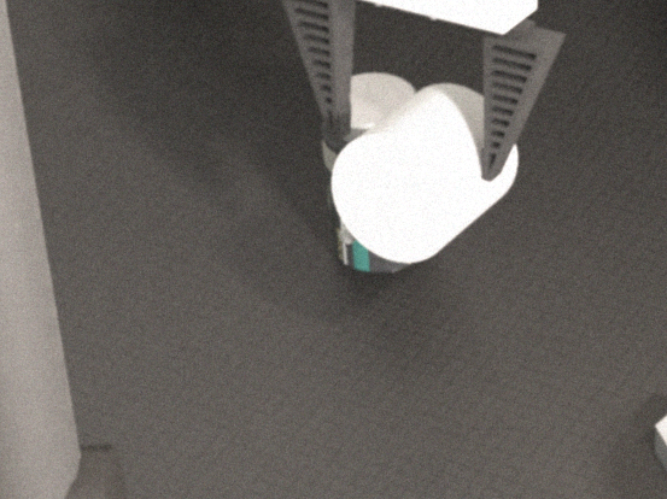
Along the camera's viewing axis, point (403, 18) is 188.5 cm out.
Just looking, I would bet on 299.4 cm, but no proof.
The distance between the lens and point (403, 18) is 188.5 cm.
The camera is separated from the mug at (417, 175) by 145.4 cm.
